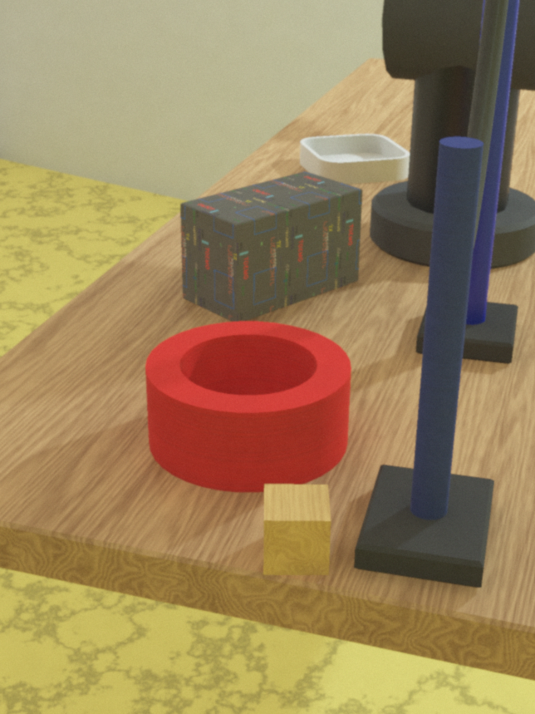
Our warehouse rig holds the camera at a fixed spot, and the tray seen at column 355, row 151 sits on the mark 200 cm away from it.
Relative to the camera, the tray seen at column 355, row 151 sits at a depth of 200 cm.
